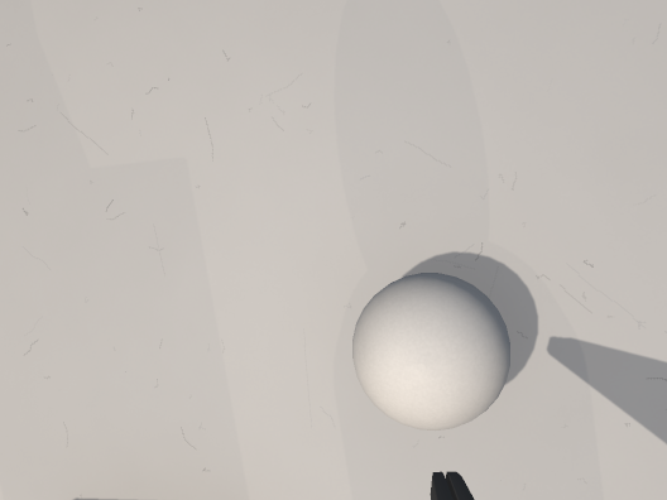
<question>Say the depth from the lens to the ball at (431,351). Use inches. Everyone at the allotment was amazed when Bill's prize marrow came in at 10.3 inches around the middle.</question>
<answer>about 6.9 inches</answer>
